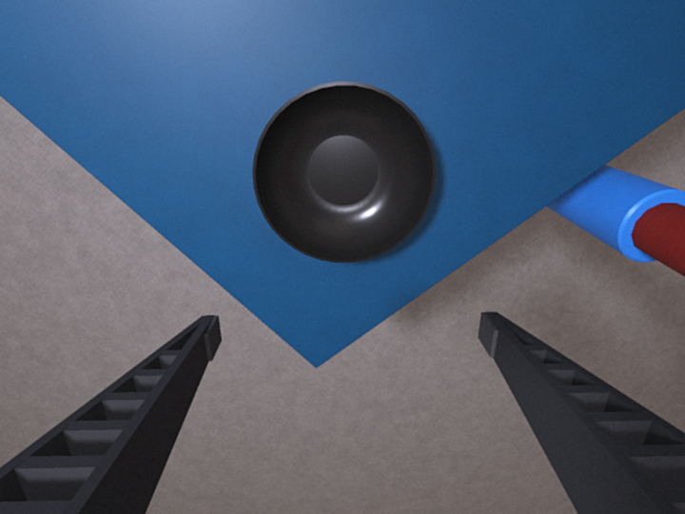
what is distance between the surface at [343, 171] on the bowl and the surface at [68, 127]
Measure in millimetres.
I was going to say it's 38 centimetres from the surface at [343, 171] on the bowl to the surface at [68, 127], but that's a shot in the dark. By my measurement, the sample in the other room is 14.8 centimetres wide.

287mm.

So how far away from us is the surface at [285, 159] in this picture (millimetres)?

411mm.

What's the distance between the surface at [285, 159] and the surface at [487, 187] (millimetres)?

227mm.

